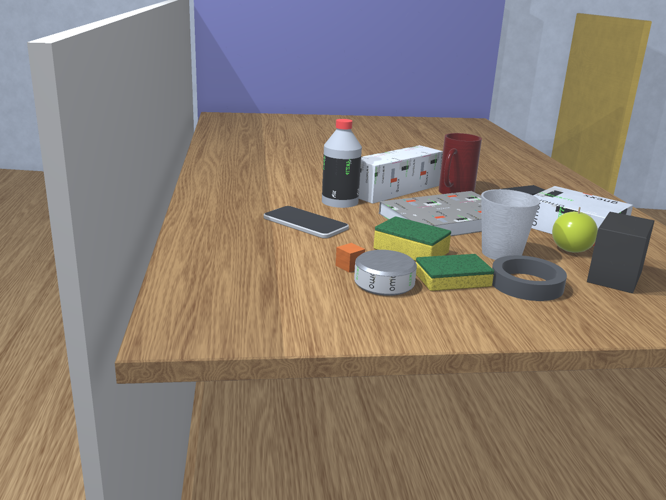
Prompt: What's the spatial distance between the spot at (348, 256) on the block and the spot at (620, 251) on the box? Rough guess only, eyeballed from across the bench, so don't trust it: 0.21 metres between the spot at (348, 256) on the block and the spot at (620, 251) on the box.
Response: 0.38 metres.

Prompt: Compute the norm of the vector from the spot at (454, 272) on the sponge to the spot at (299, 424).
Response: 1.135 metres.

